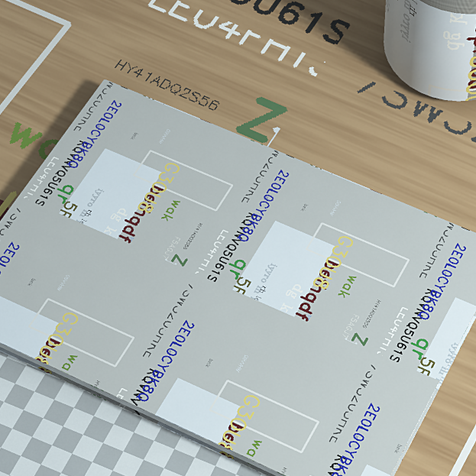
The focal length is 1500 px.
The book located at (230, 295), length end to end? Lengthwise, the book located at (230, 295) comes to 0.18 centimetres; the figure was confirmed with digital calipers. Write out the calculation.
0.18 centimetres can't be right, so I'll go by the picture.
Distance from the camera ≈ 67.9 cm
Opposite edges: (23, 190), (440, 385)
Size in pixels = √((440 − 23)² + (385 − 190)²) = 460 px
Real size = distance from the camera × size in pixels ÷ focal length = 67.9 × 460 ÷ 1500 = 20.8 cm
